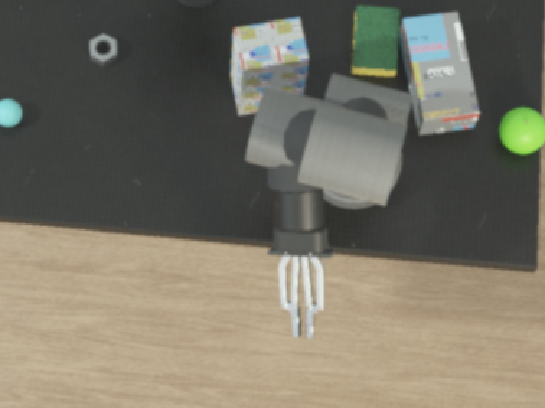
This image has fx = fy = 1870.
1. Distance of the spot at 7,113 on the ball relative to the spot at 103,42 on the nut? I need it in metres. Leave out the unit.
0.19
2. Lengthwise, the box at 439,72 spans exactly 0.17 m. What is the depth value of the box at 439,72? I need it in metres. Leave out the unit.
2.72
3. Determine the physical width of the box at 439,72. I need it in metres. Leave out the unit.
0.09
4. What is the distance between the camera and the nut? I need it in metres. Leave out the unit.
2.8
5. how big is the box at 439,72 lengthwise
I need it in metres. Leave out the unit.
0.17
